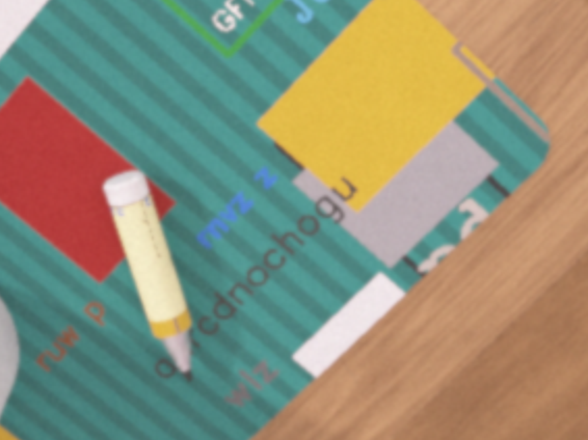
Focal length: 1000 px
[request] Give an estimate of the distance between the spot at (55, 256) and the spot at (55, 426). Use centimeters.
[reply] ~8.3 cm
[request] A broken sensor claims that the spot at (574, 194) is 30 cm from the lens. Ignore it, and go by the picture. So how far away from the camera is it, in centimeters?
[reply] ~42.2 cm
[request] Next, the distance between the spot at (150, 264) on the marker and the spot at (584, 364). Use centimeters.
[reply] ~87.1 cm
